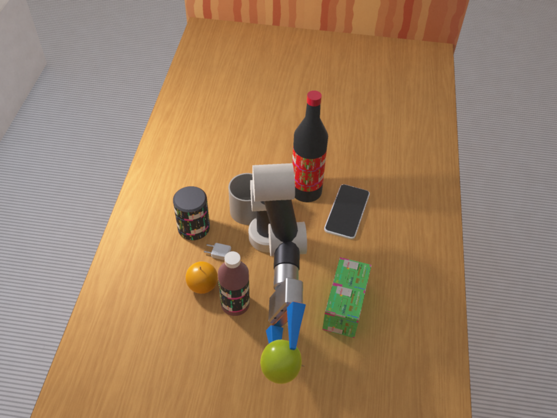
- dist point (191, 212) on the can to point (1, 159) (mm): 1495
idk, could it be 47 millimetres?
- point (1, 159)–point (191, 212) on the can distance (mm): 1495
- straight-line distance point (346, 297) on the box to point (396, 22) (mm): 990
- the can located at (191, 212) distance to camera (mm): 1353
